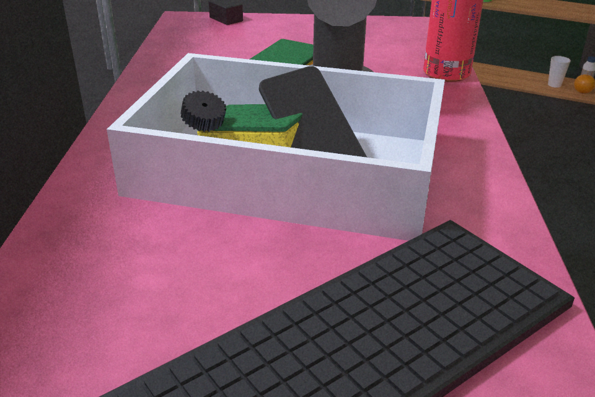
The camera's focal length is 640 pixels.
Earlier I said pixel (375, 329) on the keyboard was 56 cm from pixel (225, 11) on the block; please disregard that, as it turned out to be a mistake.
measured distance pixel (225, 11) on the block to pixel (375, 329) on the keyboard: 73 cm
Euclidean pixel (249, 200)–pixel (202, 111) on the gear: 11 cm
